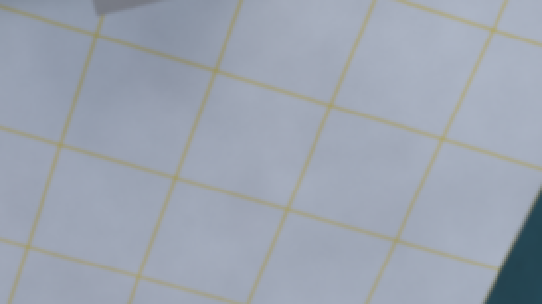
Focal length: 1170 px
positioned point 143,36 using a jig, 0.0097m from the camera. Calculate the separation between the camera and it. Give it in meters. That 0.0097m doesn't fit this picture. I'd estimate 0.388m.
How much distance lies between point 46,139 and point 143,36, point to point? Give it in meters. 0.05m
